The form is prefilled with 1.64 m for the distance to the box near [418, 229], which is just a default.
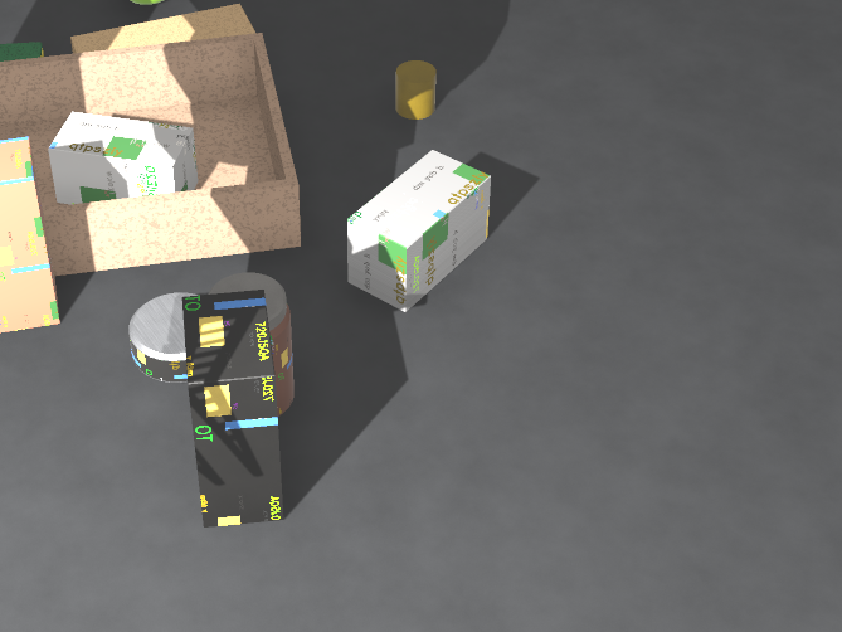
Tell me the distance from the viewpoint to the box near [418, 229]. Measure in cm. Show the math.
Physical size: about 9.8 cm
Endpoints: (383, 190), (453, 267)
Size in pixels = sqrt((453 - 383)^2 + (267 - 190)^2) = 104 px
Focal length: about 1530 px
Depth = focal length * physical size / size in pixels = 1530 * 9.8 / 104 = 144.2 cm
